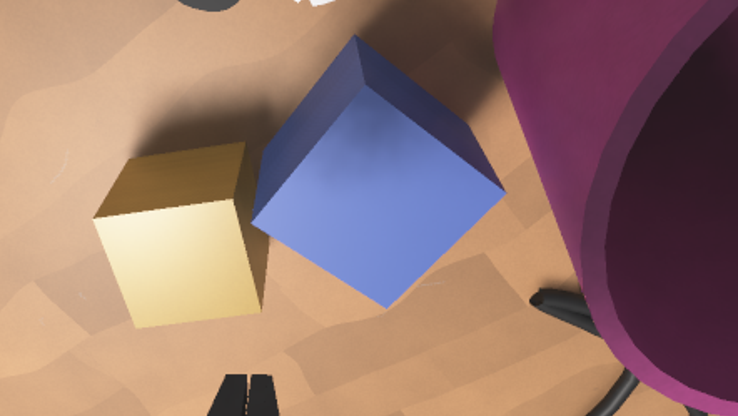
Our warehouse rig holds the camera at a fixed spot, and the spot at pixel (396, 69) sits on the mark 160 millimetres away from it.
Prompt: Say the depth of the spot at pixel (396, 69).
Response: 160 millimetres

